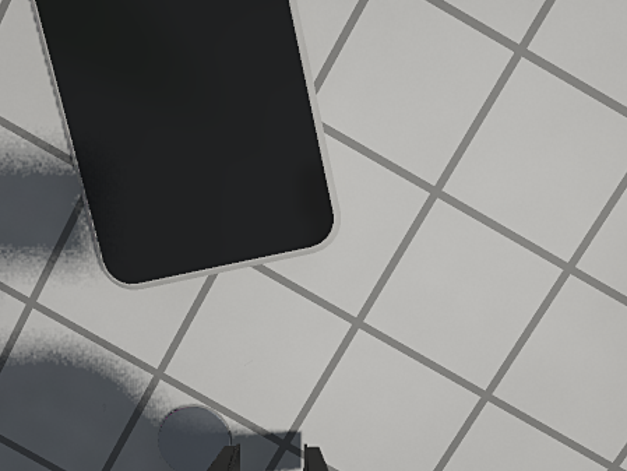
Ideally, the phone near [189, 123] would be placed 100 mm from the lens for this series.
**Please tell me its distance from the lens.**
129 mm.

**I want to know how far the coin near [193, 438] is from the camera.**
143 mm.

